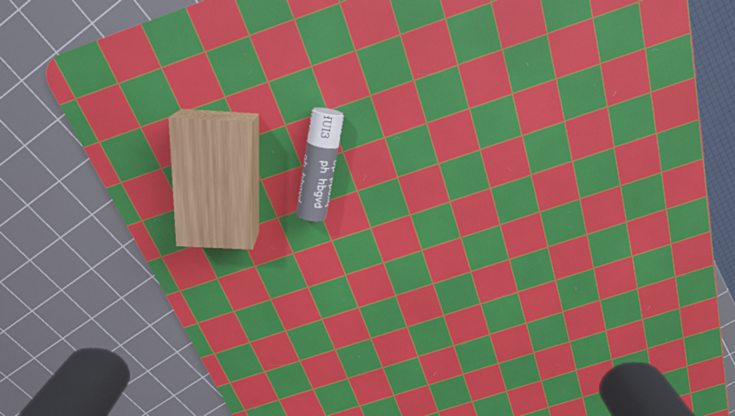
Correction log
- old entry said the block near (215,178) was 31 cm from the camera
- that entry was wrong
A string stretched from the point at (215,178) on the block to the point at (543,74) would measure 20 cm.
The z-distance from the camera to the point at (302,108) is 30 cm.
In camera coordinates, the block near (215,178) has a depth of 29 cm.
